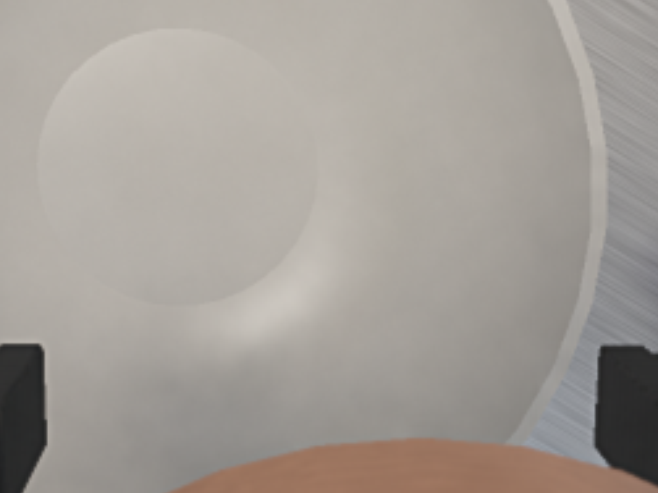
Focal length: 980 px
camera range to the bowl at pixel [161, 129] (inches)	9.7
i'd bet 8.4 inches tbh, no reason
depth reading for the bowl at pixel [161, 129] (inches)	9.7
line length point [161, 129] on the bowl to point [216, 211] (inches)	1
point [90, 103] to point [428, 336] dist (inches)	4
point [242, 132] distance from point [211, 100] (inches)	0.4
